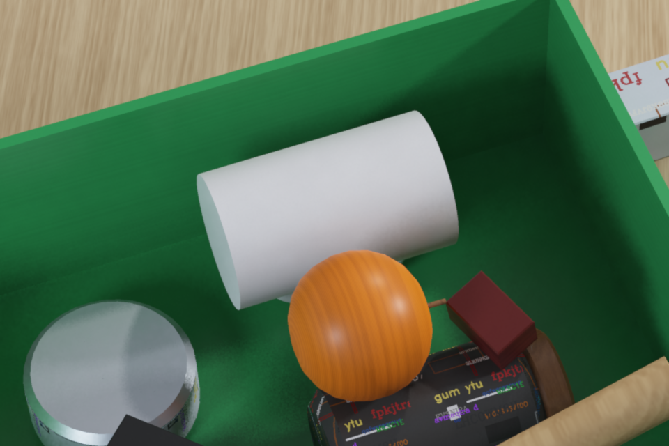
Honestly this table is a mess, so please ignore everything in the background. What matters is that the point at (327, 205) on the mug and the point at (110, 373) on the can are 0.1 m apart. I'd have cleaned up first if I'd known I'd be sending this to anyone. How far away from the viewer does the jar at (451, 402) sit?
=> 0.91 m.
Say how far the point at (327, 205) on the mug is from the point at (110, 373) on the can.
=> 0.1 m.
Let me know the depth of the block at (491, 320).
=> 0.91 m.
